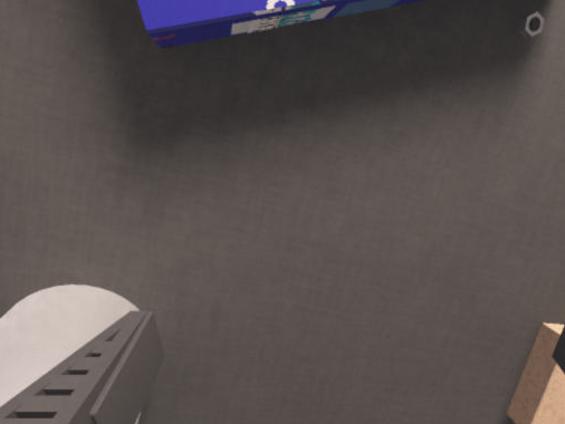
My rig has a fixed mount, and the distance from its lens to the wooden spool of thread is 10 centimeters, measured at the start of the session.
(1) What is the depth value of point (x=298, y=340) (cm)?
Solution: 21.3cm
